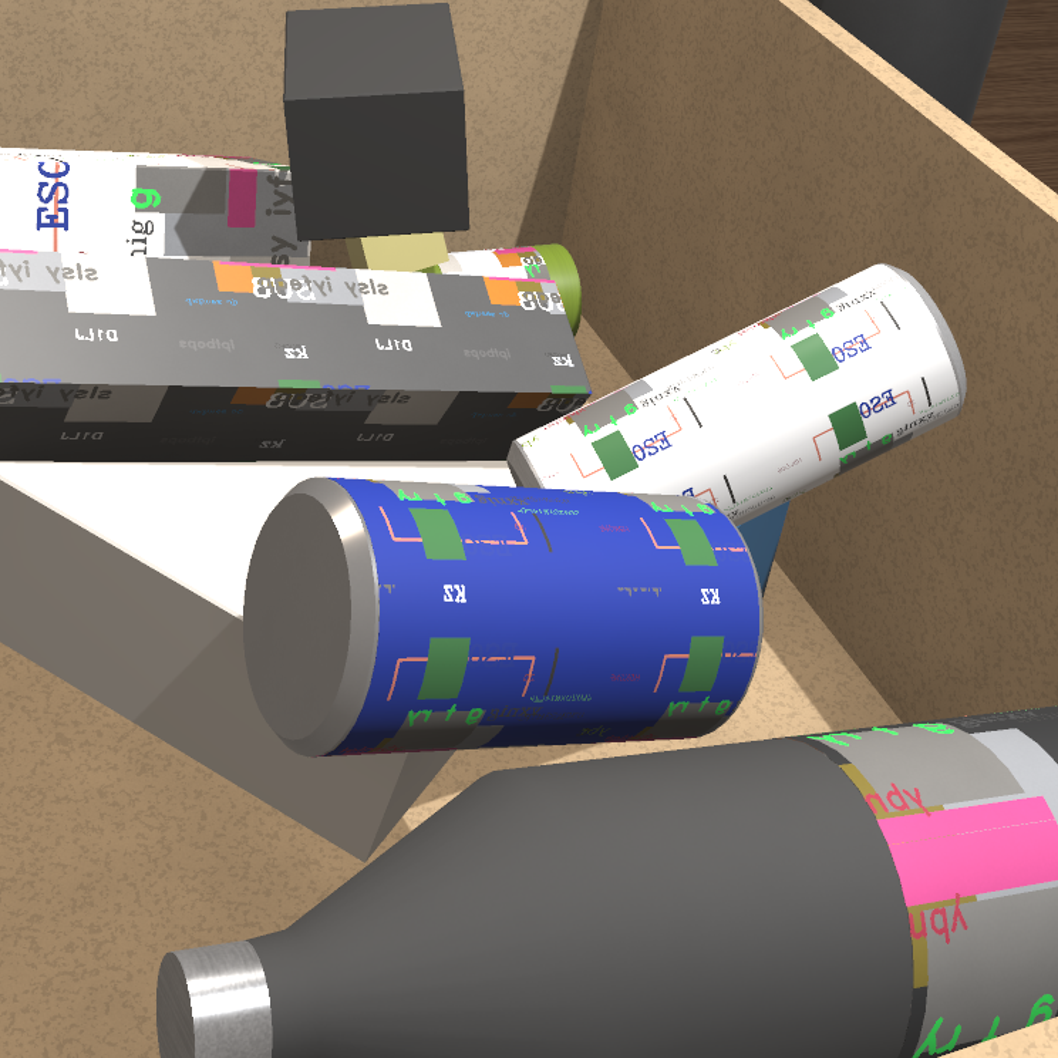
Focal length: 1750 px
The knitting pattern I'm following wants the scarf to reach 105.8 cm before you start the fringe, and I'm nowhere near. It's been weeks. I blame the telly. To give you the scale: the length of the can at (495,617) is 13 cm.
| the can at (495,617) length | 13 cm. |
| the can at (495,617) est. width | 6.2 cm. |
